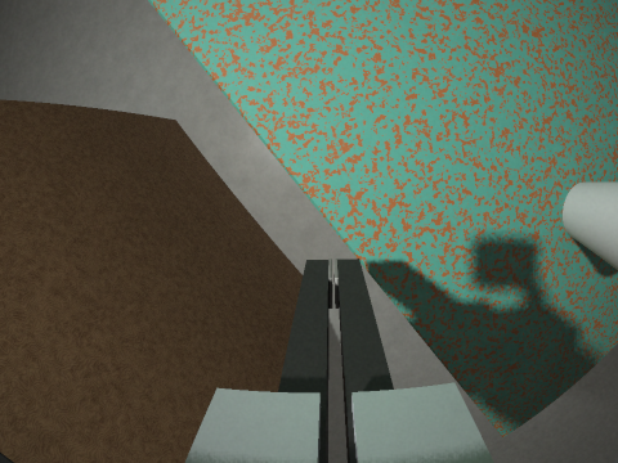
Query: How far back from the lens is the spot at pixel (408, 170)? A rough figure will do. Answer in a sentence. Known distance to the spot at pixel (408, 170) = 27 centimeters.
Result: Relative to the camera, the spot at pixel (408, 170) sits at a depth of 27 centimeters.
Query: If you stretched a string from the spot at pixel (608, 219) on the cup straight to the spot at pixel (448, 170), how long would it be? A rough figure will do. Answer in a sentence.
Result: The distance from the spot at pixel (608, 219) on the cup to the spot at pixel (448, 170) is 17 centimeters.
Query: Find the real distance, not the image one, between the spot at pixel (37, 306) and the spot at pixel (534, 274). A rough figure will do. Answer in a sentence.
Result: Taking depth into account, the spot at pixel (37, 306) and the spot at pixel (534, 274) are 71 centimeters apart.
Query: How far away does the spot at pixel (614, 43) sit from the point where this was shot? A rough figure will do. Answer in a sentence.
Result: Measured from the camera, the spot at pixel (614, 43) is 20 centimeters away.
